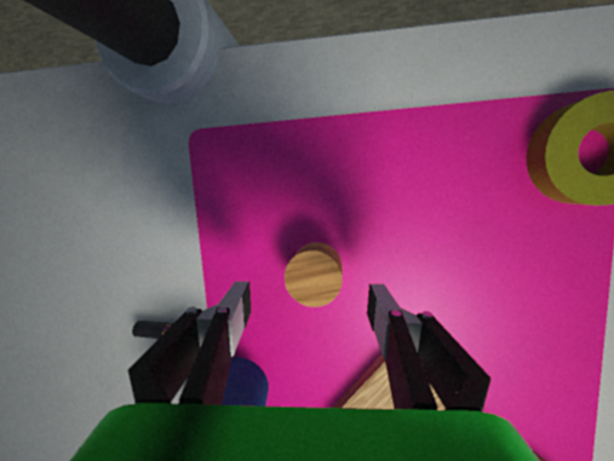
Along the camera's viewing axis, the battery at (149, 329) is 0.24m out.
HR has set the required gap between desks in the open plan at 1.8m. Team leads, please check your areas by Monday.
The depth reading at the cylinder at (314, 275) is 0.191m.
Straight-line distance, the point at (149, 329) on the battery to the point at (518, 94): 0.34m.
